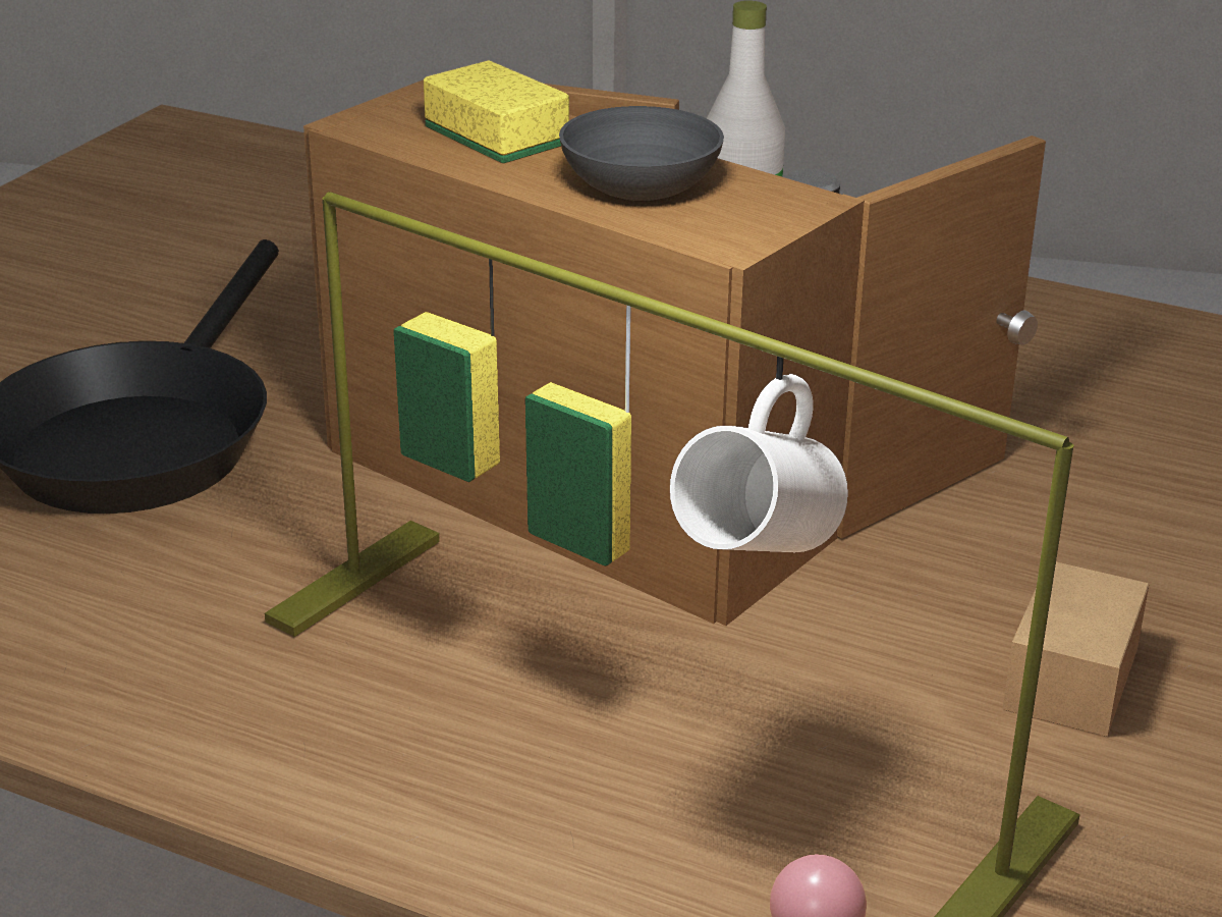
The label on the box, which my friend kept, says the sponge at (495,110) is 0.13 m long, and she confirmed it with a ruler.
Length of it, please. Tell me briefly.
It's 0.13 m long.
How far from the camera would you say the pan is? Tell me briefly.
That's 1.9 m.
